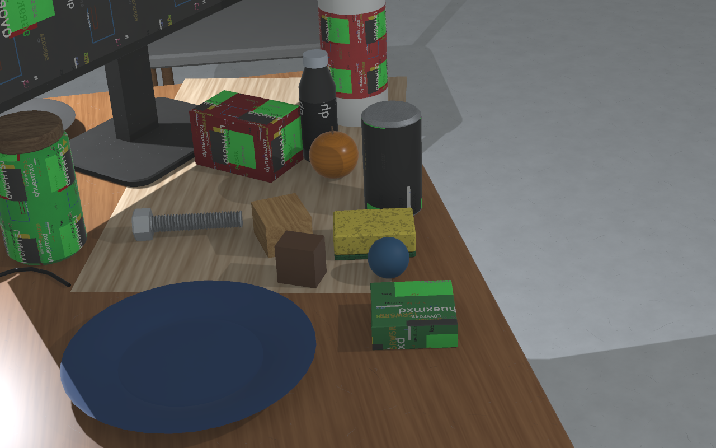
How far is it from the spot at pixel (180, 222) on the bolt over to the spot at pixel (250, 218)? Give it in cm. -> 8.4
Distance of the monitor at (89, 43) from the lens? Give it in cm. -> 128.9
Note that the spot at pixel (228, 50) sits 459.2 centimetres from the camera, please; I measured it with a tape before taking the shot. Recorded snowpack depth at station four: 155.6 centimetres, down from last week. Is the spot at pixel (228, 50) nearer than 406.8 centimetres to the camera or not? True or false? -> false
